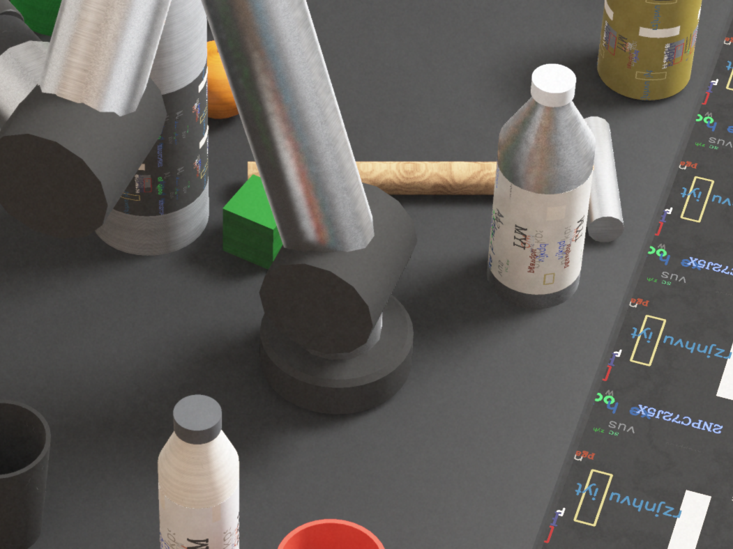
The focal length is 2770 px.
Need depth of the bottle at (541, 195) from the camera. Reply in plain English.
Maybe 1.92 m.

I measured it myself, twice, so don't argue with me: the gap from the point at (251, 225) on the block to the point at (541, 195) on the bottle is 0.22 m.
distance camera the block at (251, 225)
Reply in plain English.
The depth is 2 m.

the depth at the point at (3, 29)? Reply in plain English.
1.74 m from the camera.

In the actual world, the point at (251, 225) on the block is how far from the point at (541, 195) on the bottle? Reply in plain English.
I get 0.22 m.

